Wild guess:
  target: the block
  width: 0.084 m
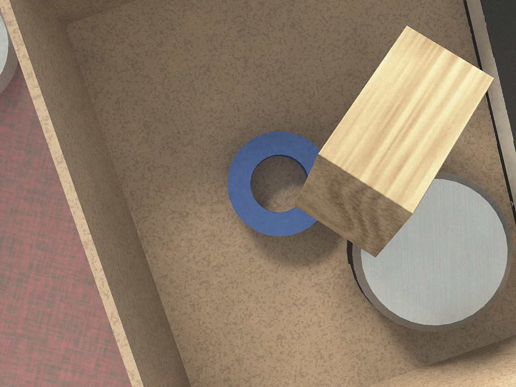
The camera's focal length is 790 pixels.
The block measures 0.048 m across.
